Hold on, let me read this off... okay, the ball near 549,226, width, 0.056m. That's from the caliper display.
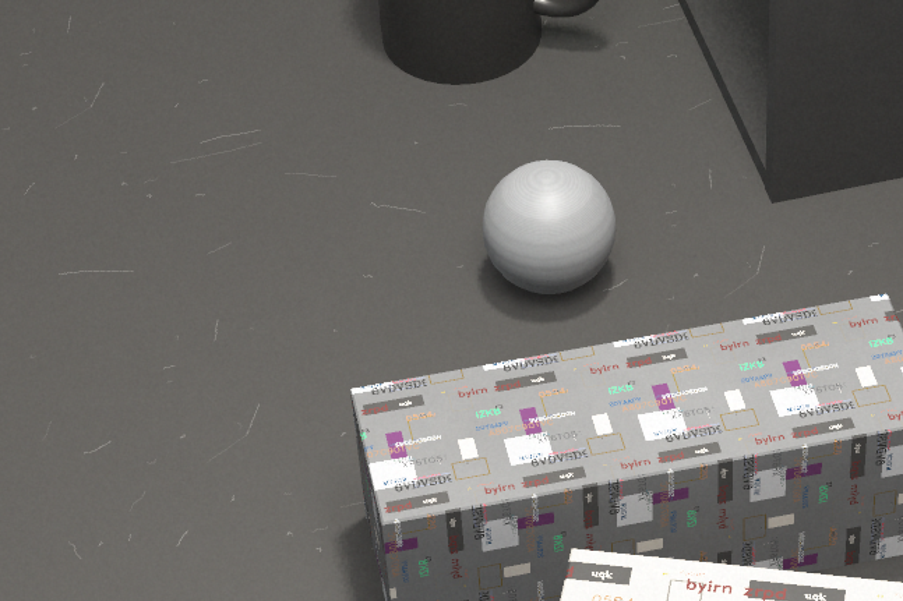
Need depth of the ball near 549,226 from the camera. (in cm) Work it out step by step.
Real span = 5.6 cm (as stated)
Edge pixels: (482, 227), (614, 227)
Span in pixels = 614 - 482 = 132 px
Focal length ~ 2830 px
Distance = focal length * real span / span in pixels = 2830 * 5.6 / 132 = 120.1 cm
